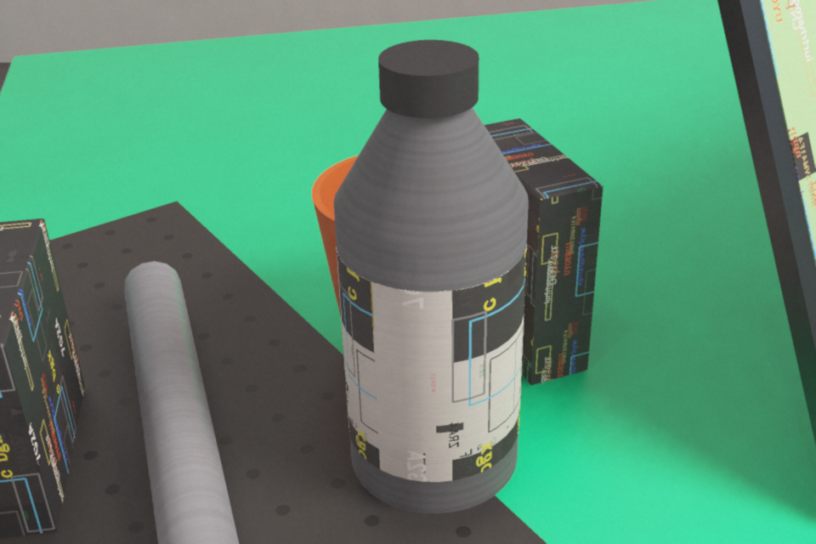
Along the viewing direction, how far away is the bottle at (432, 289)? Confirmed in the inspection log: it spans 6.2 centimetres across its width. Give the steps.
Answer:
Actual span = 6.2 cm (from the question)
Endpoints: (338, 276), (524, 276)
Span in the image = 524 - 338 = 186 px
Focal length ~ 1040 px
Distance = focal length * actual span / span in the image = 1040 * 6.2 / 186 = 34.7 cm
